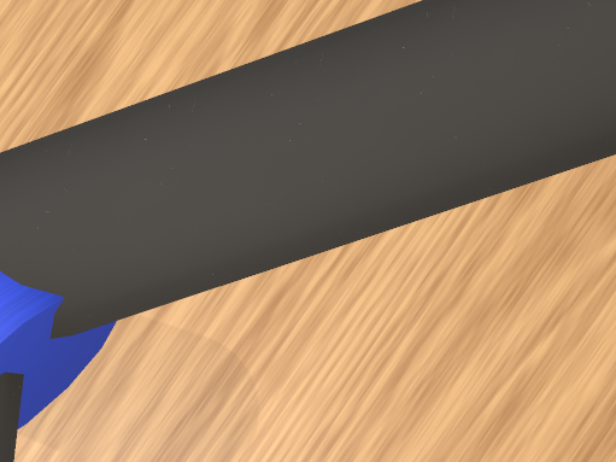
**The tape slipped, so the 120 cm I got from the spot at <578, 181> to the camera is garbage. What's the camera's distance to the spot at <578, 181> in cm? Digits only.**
155.6

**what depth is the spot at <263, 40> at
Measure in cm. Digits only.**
159.4

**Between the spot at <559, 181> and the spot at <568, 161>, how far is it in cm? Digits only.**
45.7

